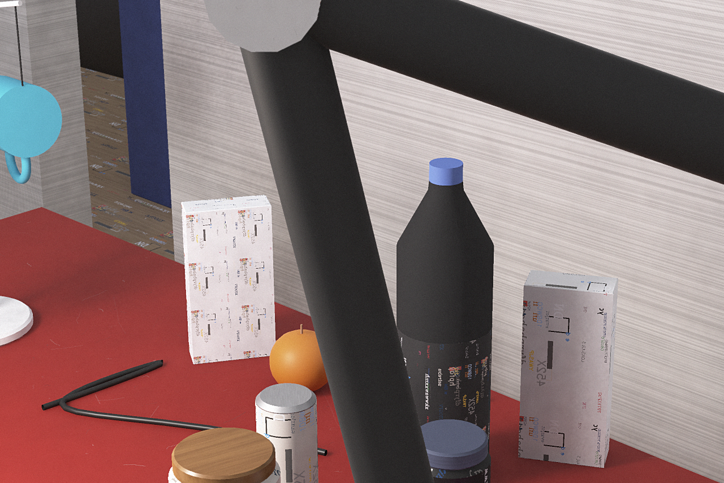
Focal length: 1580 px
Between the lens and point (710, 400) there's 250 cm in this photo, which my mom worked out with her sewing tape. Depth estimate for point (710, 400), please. 250 cm
